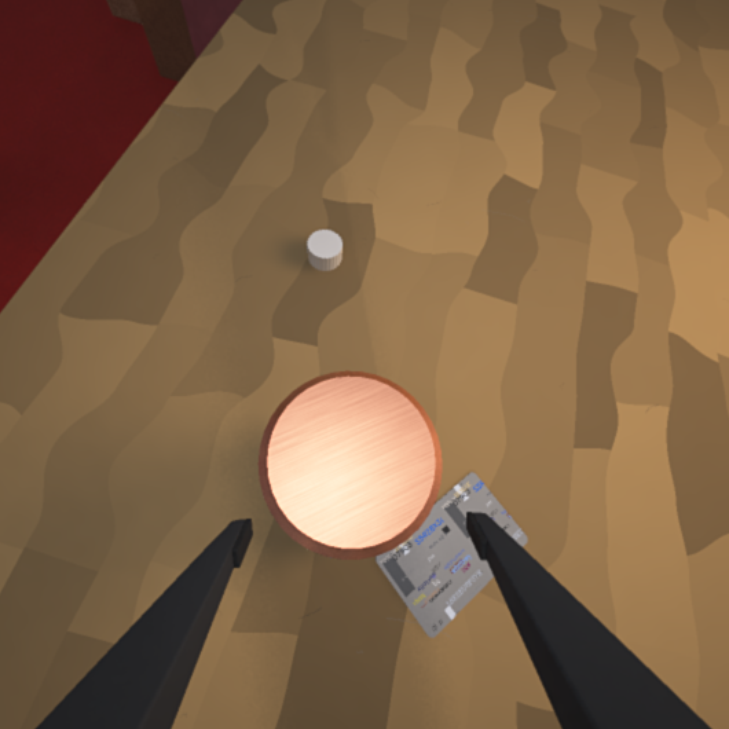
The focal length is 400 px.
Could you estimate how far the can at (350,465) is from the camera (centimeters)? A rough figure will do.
15 centimetres

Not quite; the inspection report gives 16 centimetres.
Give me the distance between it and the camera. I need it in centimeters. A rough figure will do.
16 centimetres

